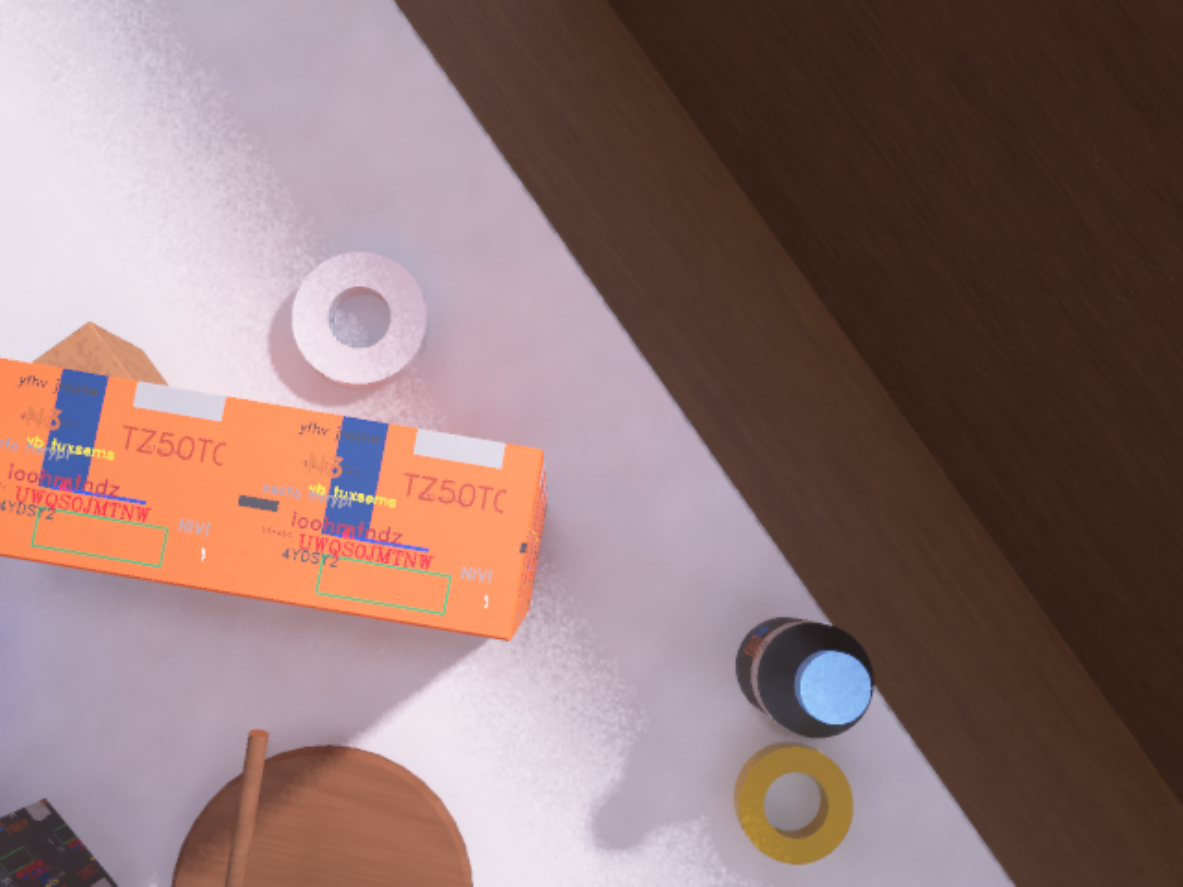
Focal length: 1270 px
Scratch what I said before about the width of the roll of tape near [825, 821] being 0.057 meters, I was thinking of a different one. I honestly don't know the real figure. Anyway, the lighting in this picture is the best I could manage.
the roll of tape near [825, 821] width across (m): 0.059
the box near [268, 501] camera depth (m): 0.364
